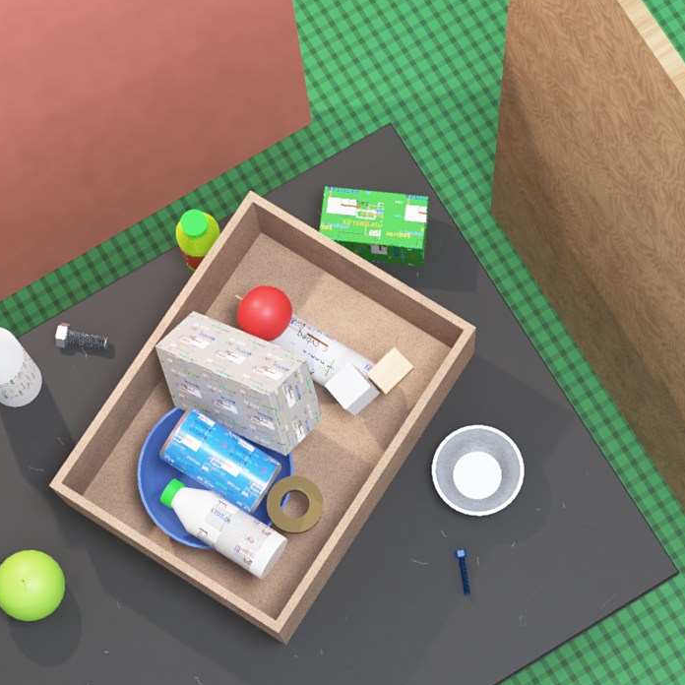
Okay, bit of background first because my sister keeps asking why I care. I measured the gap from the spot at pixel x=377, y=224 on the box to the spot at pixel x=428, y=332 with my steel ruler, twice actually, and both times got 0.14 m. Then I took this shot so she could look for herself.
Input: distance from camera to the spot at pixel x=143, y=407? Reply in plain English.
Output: 2.45 m from the camera.
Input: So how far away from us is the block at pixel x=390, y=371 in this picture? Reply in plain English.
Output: Depth: 2.37 m.
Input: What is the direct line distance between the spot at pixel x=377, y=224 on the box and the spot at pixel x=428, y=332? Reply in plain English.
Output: I get 0.14 m.
